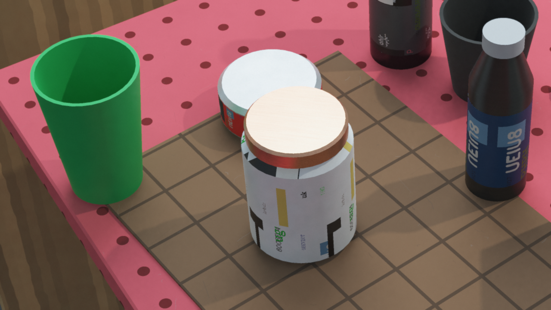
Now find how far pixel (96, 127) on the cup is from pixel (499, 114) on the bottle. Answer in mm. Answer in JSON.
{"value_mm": 295}
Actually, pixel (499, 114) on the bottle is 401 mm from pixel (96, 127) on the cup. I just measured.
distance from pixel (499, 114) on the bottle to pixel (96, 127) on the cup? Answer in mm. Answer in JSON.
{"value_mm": 401}
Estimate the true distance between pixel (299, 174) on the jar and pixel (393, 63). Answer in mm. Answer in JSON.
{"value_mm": 343}
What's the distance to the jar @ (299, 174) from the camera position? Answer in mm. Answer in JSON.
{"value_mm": 1390}
